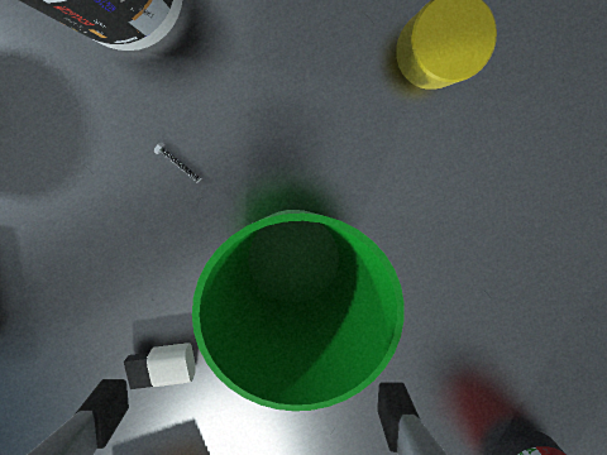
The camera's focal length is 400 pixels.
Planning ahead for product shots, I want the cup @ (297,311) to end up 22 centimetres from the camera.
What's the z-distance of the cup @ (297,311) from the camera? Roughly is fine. Roughly 24 centimetres
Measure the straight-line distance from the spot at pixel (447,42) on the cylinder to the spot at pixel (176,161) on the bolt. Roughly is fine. Roughly 15 centimetres
